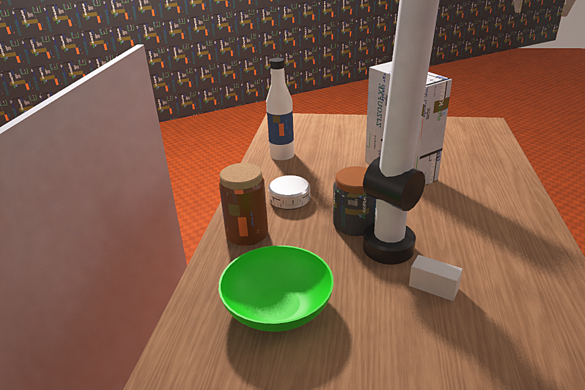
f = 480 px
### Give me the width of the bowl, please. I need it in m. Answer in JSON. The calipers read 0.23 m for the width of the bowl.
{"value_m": 0.23}

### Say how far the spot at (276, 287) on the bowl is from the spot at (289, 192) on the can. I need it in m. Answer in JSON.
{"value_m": 0.334}

